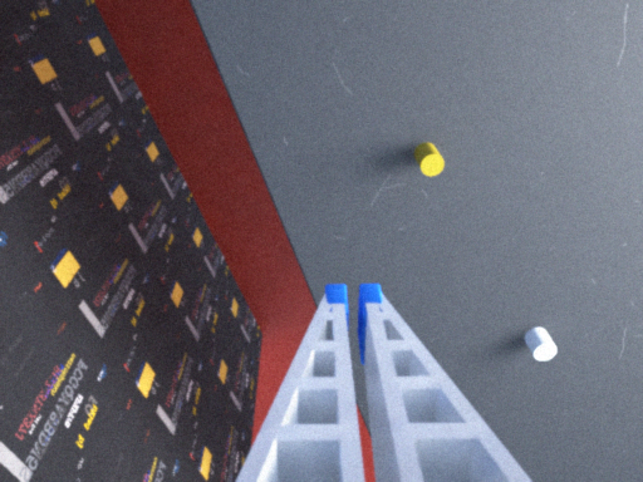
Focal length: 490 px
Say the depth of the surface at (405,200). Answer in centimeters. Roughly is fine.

42 cm

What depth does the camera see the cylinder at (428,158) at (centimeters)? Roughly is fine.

38 cm

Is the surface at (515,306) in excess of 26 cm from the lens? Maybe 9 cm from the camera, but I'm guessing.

Yep

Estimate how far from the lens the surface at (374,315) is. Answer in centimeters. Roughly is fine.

13 cm

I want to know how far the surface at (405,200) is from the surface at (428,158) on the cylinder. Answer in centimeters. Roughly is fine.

6 cm

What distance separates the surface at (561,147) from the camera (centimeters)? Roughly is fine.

40 cm

